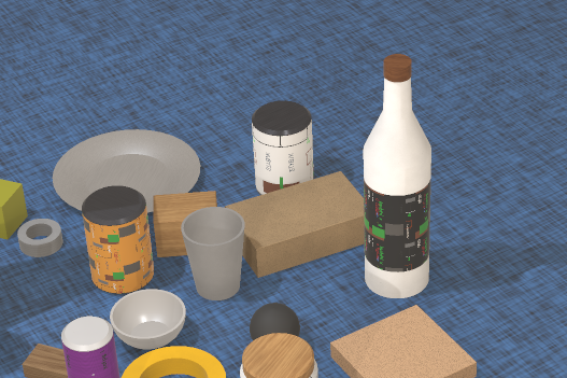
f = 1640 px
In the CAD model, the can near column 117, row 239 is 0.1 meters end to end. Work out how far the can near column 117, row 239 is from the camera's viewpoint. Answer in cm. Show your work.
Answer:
True size = 10.0 cm (given)
Edges: (111, 187), (126, 293)
Size in the image = sqrt((126 - 111)^2 + (293 - 187)^2) = 107 px
Distance = focal length * true size / size in the image = 1640 * 10.0 / 107 = 153.3 cm
